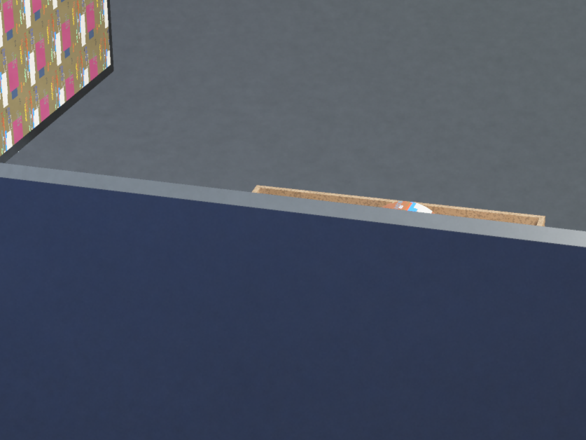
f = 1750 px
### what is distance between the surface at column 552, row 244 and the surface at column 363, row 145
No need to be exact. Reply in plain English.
My estimate is 351 centimetres.

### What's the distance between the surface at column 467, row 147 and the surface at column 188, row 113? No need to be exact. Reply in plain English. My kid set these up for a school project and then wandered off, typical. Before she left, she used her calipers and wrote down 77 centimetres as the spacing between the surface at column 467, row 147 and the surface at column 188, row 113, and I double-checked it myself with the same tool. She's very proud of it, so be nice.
It comes to 77 centimetres.

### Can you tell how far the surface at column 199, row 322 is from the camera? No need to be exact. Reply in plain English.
It's 107 centimetres away.

